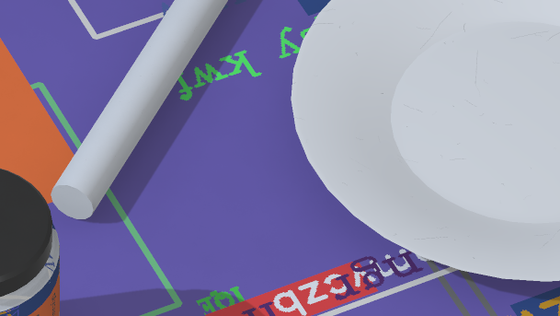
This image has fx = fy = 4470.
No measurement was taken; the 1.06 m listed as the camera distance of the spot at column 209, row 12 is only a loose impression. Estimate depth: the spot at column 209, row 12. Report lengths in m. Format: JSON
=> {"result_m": 2.45}
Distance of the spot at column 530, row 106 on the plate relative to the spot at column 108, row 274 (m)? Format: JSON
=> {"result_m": 0.26}
